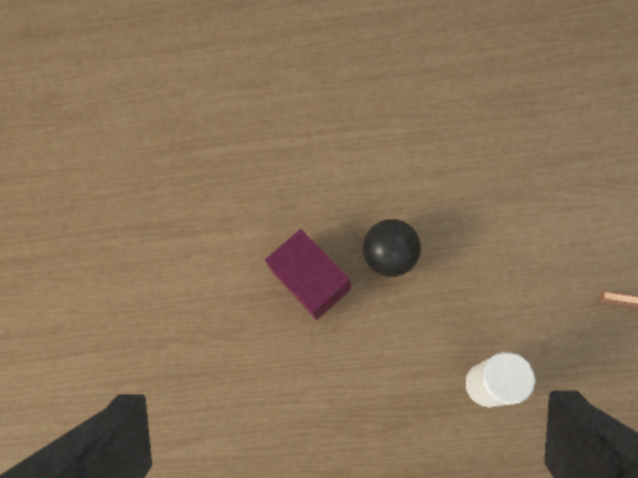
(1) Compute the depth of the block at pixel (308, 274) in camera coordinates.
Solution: 343 mm.
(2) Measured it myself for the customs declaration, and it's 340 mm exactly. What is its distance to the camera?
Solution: 340 mm.
